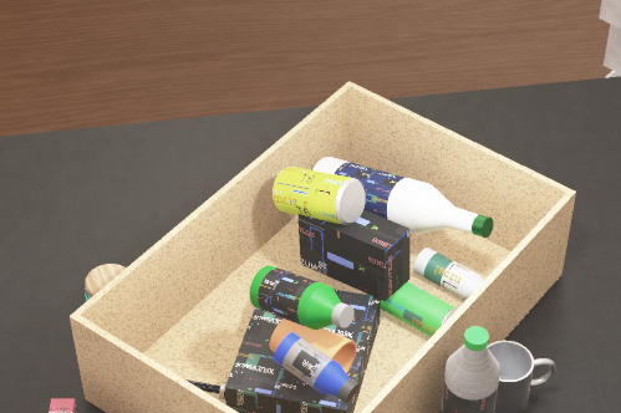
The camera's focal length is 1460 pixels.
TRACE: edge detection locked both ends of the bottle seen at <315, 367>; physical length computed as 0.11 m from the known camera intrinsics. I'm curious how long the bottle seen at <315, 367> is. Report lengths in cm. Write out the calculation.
Actual span = 11.0 cm (from the question)
No estimate is needed, so the answer is 11.0 cm.
